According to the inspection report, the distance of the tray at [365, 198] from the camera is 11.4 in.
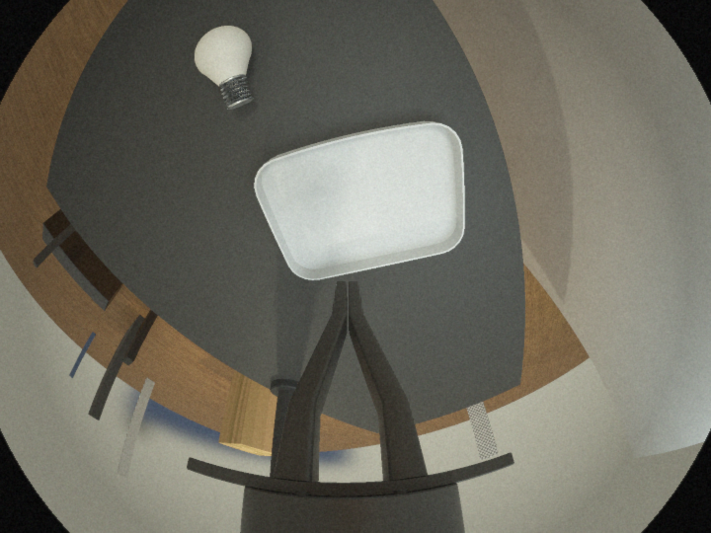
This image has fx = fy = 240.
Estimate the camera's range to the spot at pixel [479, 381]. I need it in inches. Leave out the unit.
26.8
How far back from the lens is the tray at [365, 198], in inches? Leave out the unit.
11.4
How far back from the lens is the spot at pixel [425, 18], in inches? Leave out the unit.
6.1
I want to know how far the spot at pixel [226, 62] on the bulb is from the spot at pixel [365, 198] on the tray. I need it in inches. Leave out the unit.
8.7
